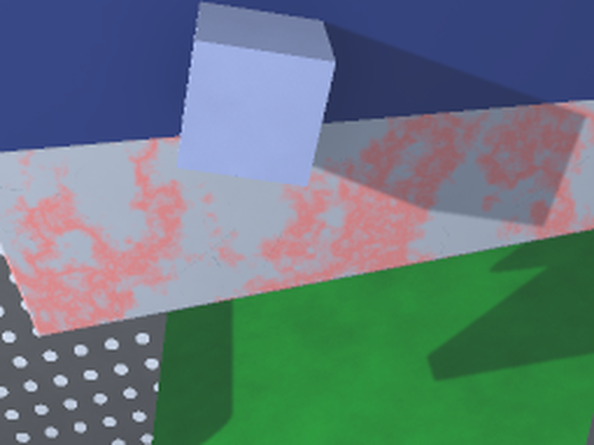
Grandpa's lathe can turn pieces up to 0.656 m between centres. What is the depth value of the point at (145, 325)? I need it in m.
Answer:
Measured from the camera, the point at (145, 325) is 1.358 m away.
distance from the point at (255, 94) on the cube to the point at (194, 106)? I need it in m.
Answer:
The 3D distance between the point at (255, 94) on the cube and the point at (194, 106) comes to 0.026 m.
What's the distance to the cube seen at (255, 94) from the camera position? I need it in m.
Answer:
The camera sees the cube seen at (255, 94) at a depth of 0.358 m.
